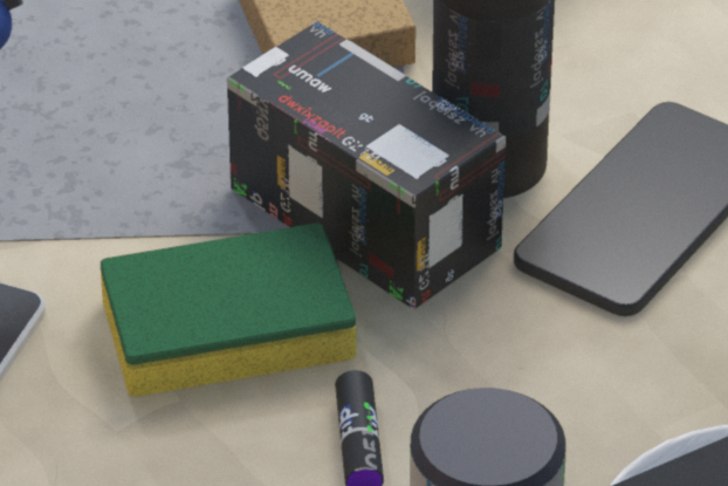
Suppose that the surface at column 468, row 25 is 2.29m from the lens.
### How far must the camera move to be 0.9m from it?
1.39m.

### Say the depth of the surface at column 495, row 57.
2.3m.

